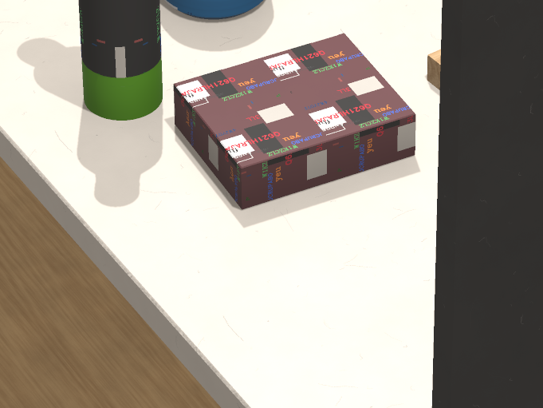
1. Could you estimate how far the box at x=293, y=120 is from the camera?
2.53 metres.
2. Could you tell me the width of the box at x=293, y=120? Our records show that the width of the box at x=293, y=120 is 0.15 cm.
Roughly 0.15 metres. The 0.15 cm figure must have the wrong number or unit.
